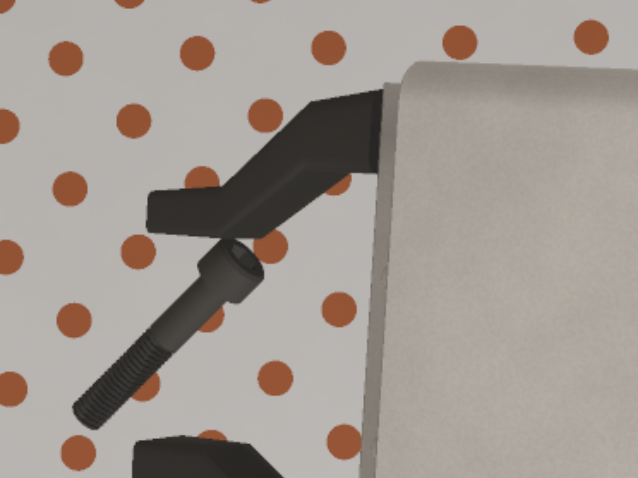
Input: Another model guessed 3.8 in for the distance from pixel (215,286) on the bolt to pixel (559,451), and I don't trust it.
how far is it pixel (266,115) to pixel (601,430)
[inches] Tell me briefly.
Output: The straight-line distance between pixel (266,115) and pixel (601,430) is 36 in.
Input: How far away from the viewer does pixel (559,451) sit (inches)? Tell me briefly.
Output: The camera sees pixel (559,451) at a depth of 18.3 in.
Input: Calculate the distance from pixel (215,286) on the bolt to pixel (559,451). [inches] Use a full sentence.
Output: As the crow flies, pixel (215,286) on the bolt to pixel (559,451) is 3.4 in.
